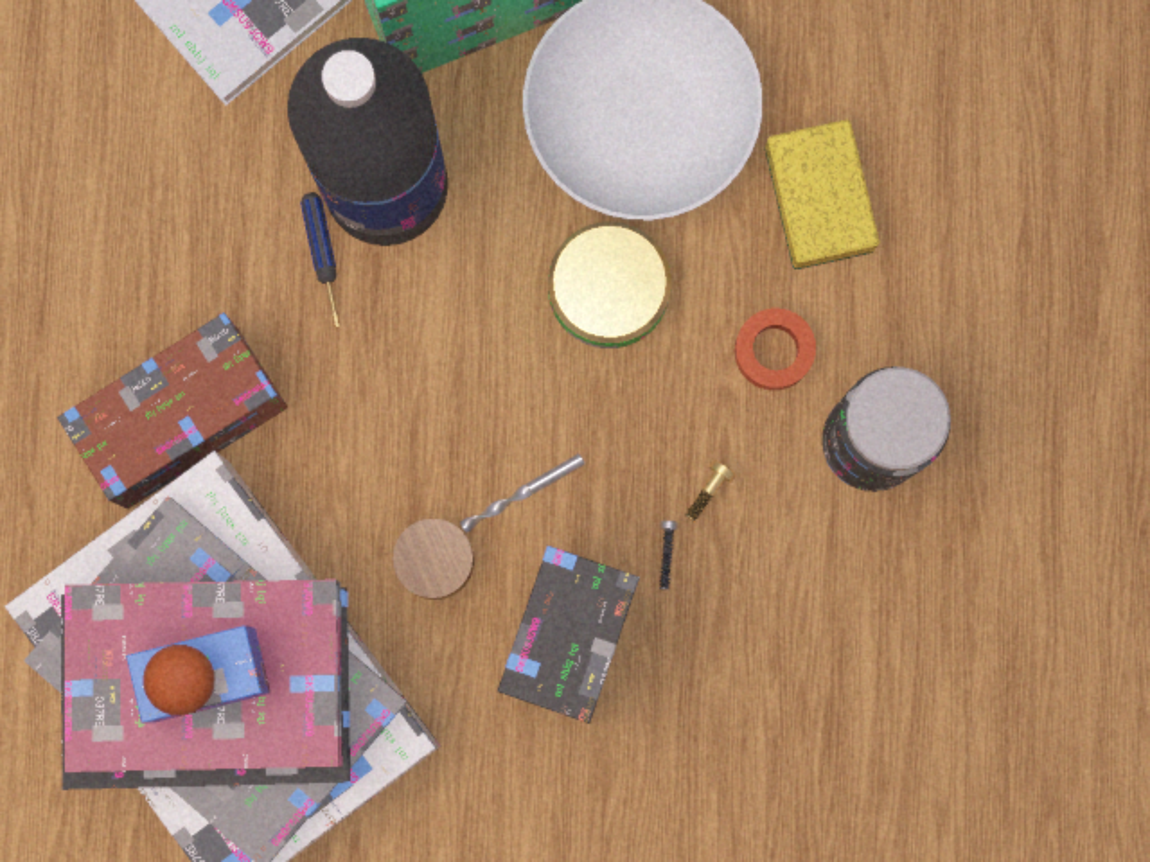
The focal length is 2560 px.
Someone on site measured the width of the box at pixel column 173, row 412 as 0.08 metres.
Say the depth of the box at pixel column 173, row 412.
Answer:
1.75 metres
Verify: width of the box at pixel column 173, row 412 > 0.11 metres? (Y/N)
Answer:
N
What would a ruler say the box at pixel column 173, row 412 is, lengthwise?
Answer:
0.14 metres
